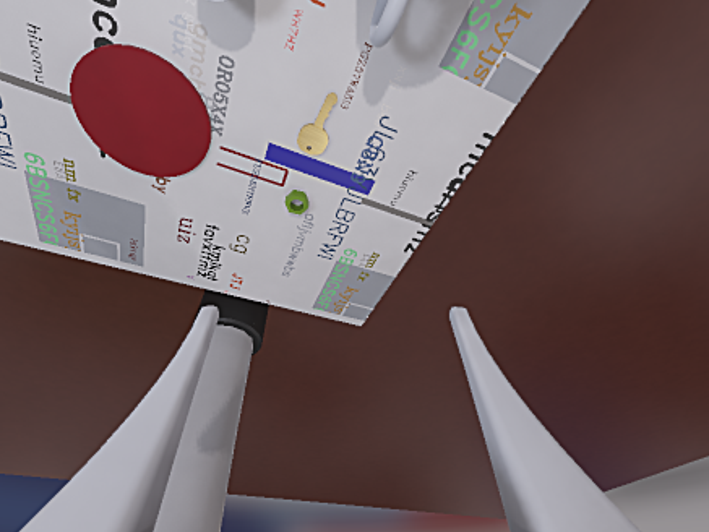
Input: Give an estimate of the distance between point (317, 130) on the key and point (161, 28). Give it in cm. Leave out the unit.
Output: 12.3
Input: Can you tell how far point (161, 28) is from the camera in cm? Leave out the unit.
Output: 24.1
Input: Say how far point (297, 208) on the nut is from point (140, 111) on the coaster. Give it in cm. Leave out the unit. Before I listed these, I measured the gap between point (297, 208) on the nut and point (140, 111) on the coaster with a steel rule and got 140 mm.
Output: 14
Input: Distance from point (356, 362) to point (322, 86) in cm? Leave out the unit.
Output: 192.3
